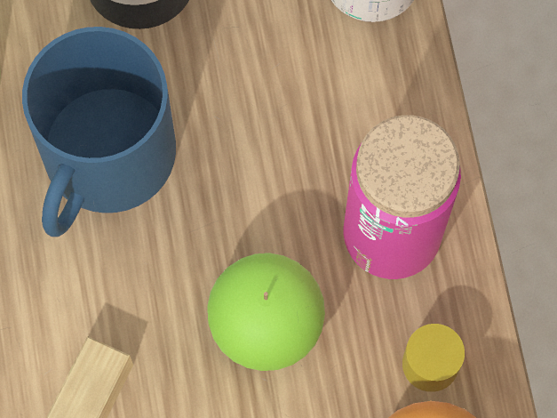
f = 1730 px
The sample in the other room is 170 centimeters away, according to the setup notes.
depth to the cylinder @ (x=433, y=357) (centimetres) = 107.6
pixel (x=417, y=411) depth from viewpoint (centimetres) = 103.8
